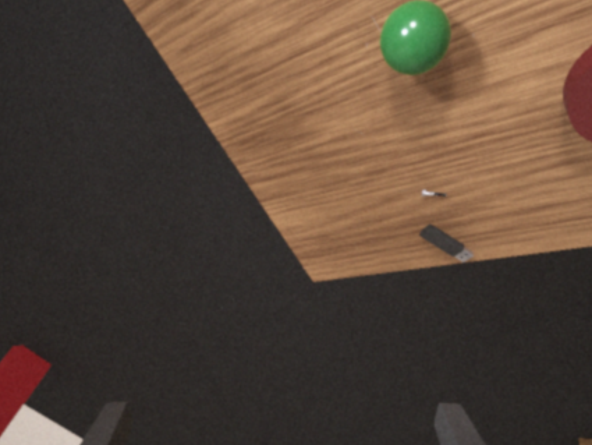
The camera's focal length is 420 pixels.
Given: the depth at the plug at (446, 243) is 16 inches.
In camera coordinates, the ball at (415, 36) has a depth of 10.1 inches.
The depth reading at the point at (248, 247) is 67.5 inches.
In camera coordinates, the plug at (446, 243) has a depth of 16 inches.
